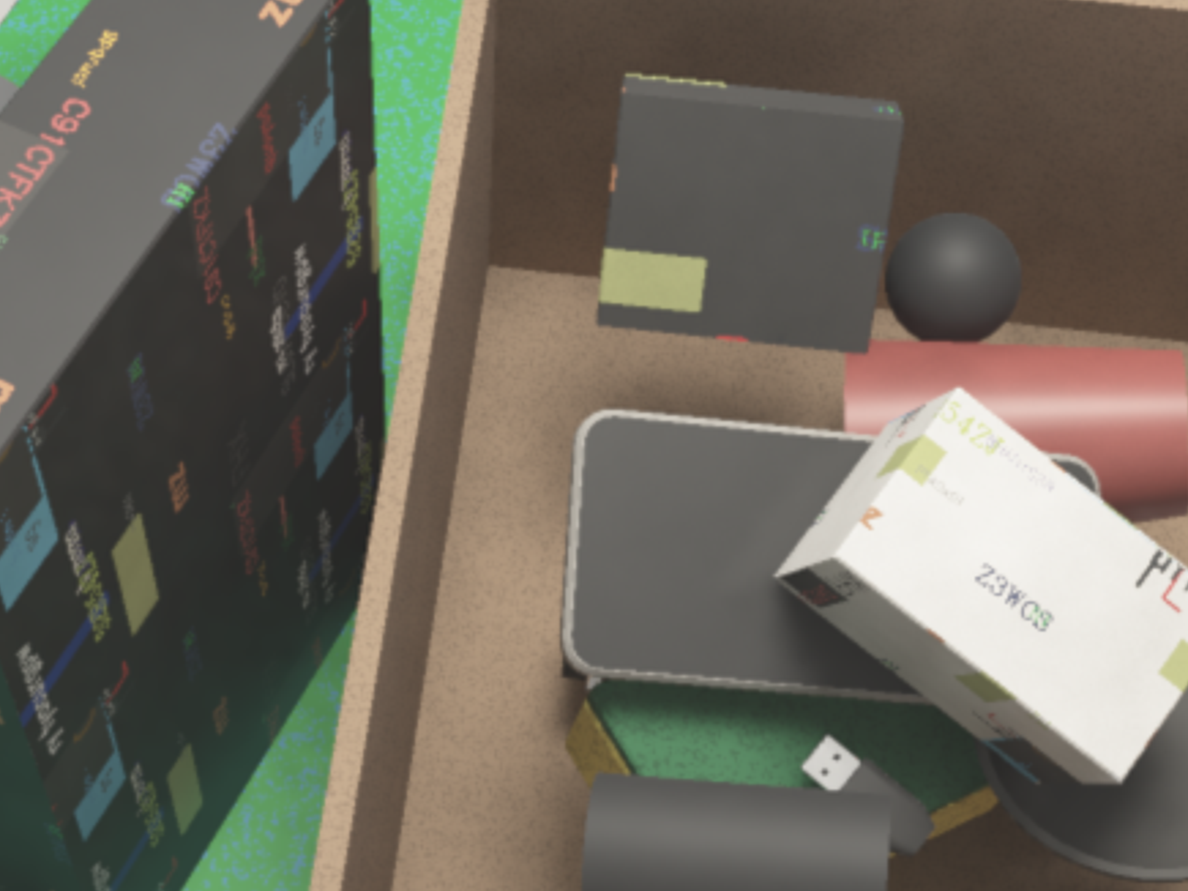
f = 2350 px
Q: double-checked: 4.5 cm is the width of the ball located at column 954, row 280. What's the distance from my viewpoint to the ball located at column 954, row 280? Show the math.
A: True size = 4.5 cm (your figure)
Edges: (886, 278), (1020, 278)
Size in the image = 1020 - 886 = 134 px
Distance = focal length · true size / size in the image = 2350 · 4.5 / 134 = 78.9 cm
